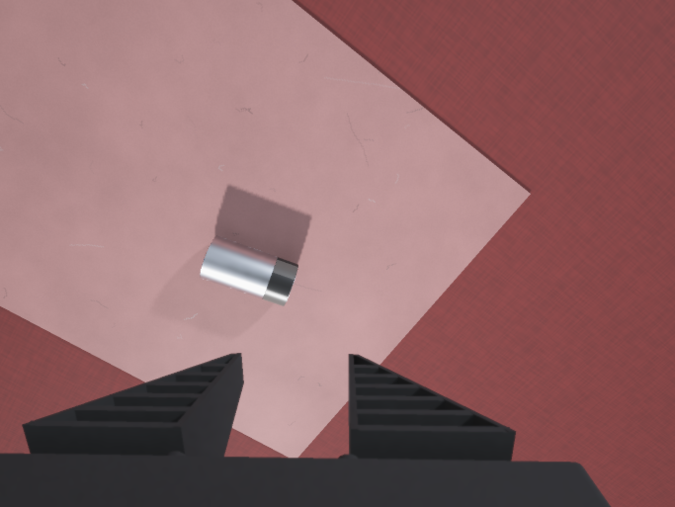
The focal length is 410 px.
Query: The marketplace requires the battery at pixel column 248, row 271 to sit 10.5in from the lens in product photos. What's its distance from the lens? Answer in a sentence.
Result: The battery at pixel column 248, row 271 has a depth from the camera of 8.7in.
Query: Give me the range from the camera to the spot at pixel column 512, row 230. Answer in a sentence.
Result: The z-distance from the camera to the spot at pixel column 512, row 230 is 9.6in.
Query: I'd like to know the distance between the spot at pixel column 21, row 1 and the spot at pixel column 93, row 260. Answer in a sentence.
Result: A string stretched from the spot at pixel column 21, row 1 to the spot at pixel column 93, row 260 would measure 5.3in.
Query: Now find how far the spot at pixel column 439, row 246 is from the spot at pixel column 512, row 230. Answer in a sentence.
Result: The vector from the spot at pixel column 512, row 230 to the spot at pixel column 439, row 246 has a length of 1.8in.
